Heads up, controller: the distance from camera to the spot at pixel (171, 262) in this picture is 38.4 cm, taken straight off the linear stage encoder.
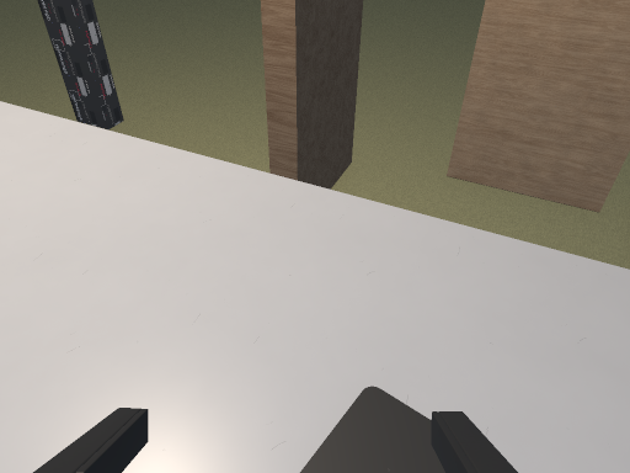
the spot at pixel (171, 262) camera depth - 38.4 cm.
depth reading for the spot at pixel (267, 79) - 99.4 cm.
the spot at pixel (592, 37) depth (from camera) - 107.4 cm.
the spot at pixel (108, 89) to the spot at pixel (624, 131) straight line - 151 cm.
